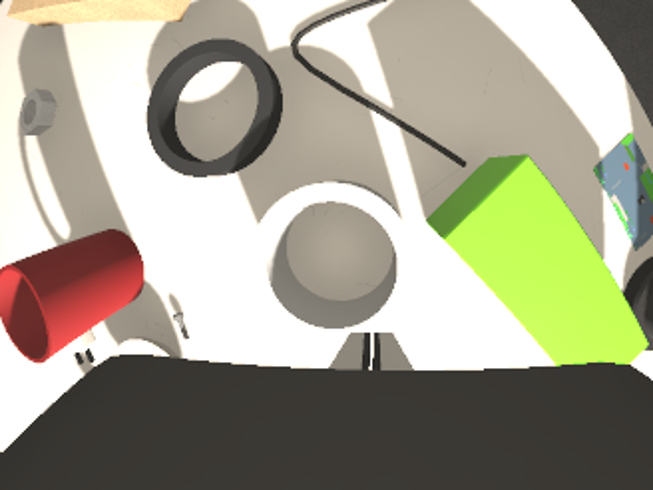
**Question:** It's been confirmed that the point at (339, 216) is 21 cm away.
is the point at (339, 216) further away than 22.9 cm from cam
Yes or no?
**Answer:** no

